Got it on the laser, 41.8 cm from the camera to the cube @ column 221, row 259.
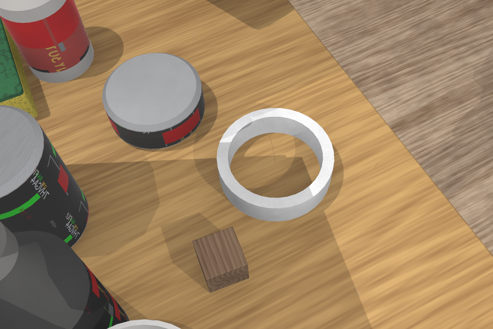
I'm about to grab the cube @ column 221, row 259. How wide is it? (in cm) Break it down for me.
Depth ≈ 41.8 cm, as given
Endpoints: (200, 267), (242, 251)
Span in the image = √((242 − 200)² + (267 − 251)²) = 45 px
Focal length ≈ 540 px
Physical span = depth × span in the image ÷ focal length = 41.8 × 45 ÷ 540 = 3.5 cm
